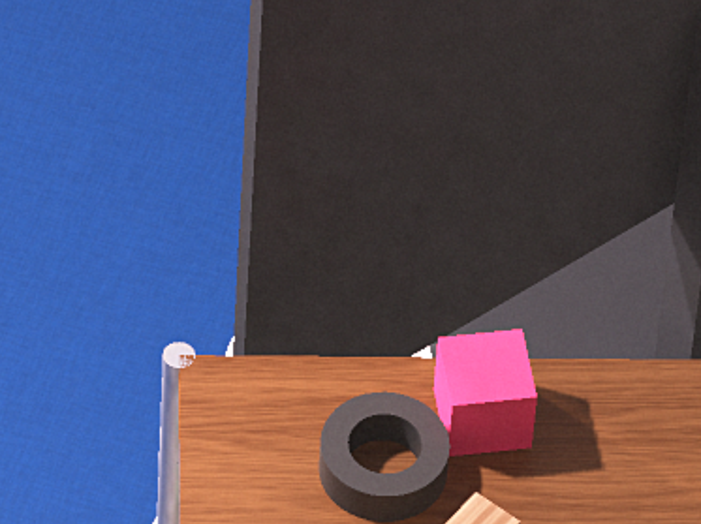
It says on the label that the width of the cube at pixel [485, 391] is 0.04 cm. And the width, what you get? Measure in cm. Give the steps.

0.04 cm can't be right, so I'll go by the picture.
Distance from the camera ≈ 315.9 cm
Opposite edges: (437, 397), (534, 387)
Size in pixels = √((534 − 437)² + (397 − 387)²) = 98 px
Focal length ≈ 7330 px
Actual size = distance from the camera × size in pixels ÷ focal length = 315.9 × 98 ÷ 7330 = 4.2 cm
